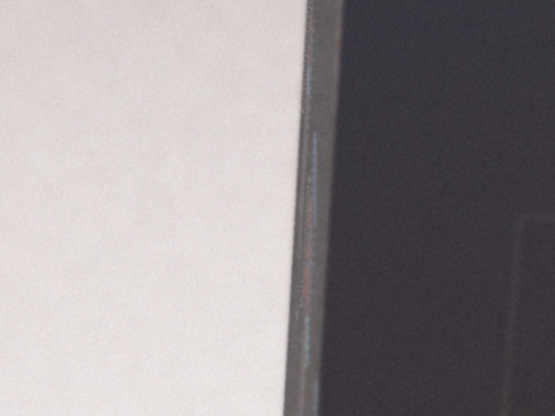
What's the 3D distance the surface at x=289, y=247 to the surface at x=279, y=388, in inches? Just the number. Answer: 10.6
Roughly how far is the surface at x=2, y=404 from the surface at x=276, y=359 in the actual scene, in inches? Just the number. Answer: 8.7
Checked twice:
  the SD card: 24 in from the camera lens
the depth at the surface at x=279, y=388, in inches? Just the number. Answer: 106.8
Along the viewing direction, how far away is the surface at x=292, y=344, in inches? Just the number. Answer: 19.7
